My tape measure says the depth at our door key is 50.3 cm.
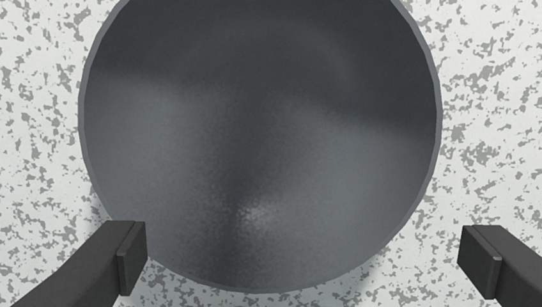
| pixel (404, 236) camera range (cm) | 28.8 |
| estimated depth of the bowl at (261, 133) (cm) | 26.4 |
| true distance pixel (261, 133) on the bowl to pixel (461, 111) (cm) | 12.3 |
